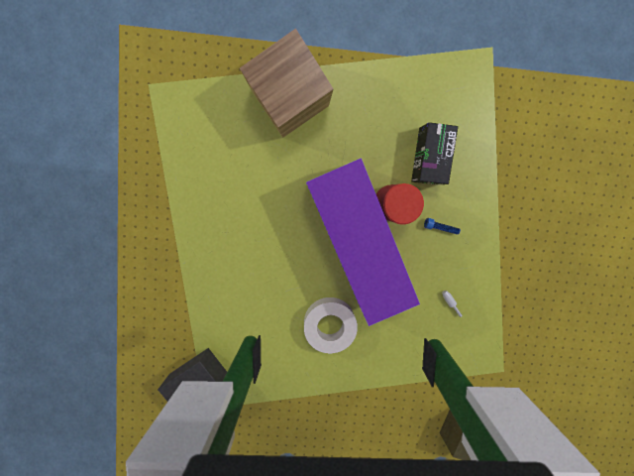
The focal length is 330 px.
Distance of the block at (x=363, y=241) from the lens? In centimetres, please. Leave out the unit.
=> 32.8
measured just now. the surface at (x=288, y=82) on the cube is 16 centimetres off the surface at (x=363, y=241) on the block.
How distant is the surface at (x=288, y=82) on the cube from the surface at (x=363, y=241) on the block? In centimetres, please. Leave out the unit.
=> 16
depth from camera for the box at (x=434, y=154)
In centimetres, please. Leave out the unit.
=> 33.6
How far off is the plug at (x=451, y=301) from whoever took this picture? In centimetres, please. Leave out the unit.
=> 38
